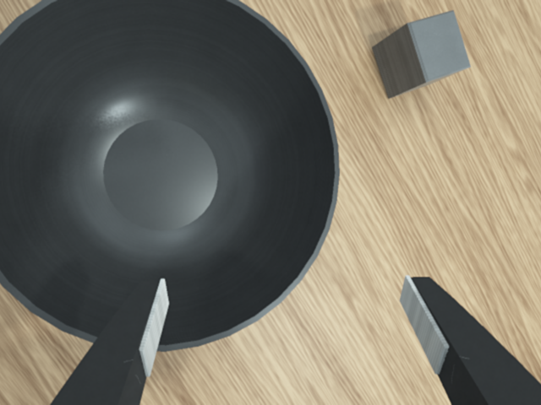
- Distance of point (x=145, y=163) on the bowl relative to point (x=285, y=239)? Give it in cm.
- 10.2 centimeters
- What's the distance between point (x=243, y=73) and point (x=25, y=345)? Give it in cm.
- 21 centimeters
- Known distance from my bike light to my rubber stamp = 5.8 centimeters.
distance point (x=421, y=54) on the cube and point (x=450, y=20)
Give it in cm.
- 3.8 centimeters
